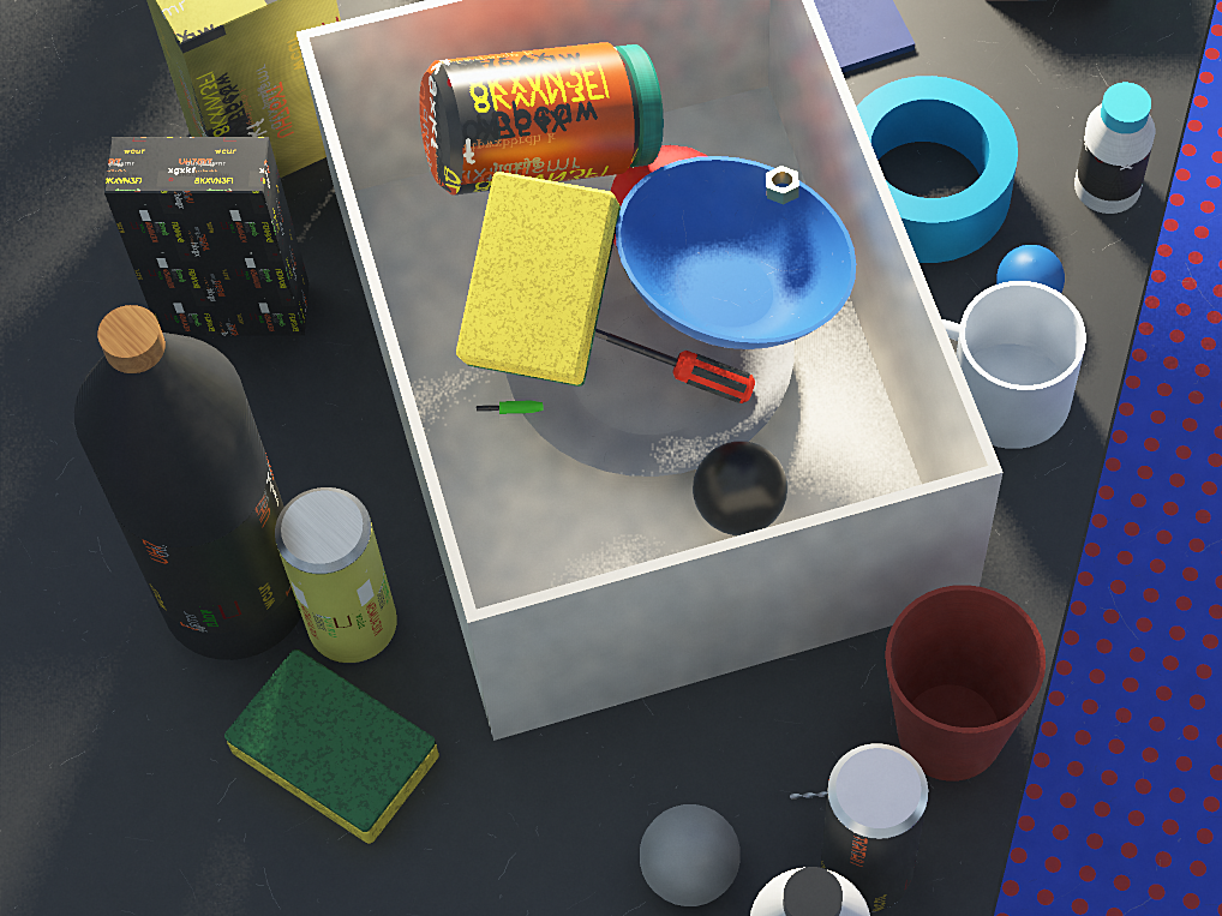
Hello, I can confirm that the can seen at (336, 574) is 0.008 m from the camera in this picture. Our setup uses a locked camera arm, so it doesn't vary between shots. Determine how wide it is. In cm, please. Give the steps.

0.008 m can't be right, so I'll go by the picture.
Depth ≈ 145.7 cm
Endpoints: (293, 590), (380, 560)
Size in the image = √((380 − 293)² + (590 − 560)²) = 92 px
Focal length ≈ 2610 px
True size = depth × size in the image / focal length = 145.7 × 92 / 2610 = 5.1 cm
